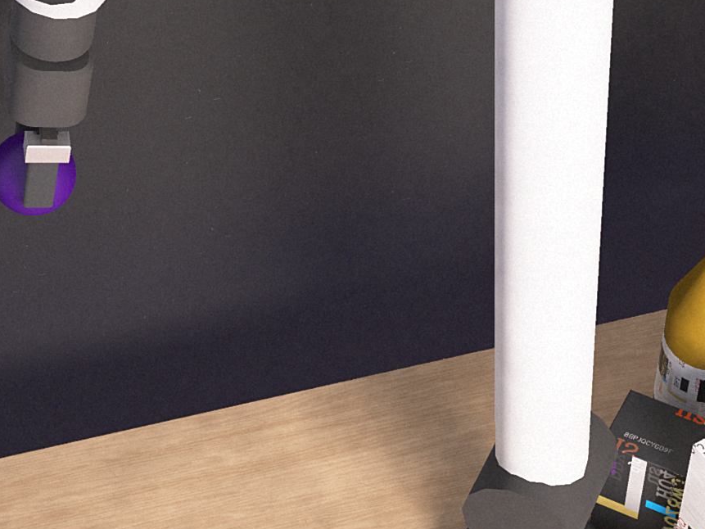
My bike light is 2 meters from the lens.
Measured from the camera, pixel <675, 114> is 1.87 meters away.
